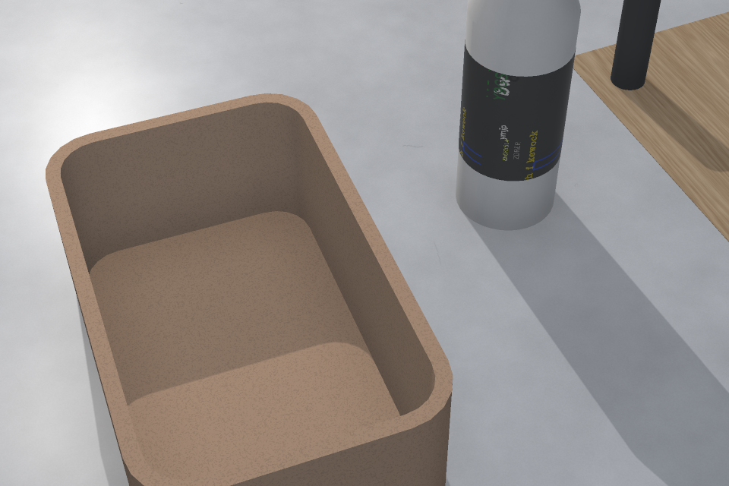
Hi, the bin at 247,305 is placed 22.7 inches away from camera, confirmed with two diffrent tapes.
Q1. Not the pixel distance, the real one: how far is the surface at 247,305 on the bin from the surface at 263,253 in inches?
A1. 1.4

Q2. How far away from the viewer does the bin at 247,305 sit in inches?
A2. 22.7

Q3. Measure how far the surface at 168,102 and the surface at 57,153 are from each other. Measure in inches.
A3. 5.8

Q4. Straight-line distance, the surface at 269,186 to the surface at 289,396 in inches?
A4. 4.7

